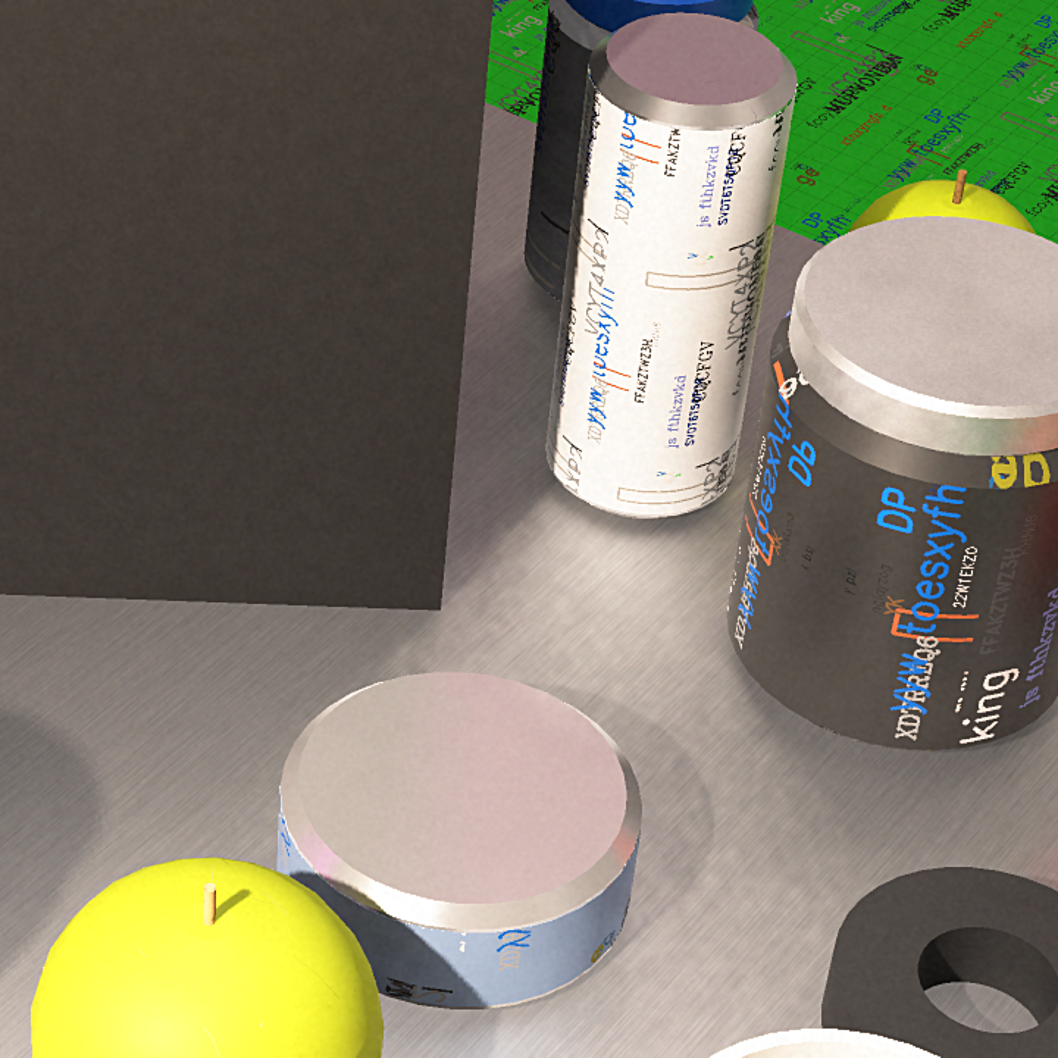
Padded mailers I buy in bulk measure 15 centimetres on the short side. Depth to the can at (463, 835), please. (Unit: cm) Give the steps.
True span ≈ 8.2 cm
Endpoints: (280, 818), (634, 862)
Apparent span = √((634 − 280)² + (862 − 818)²) = 357 px
Focal length ≈ 3040 px
Depth = focal length × true span ÷ apparent span = 3040 × 8.2 ÷ 357 = 69.8 cm
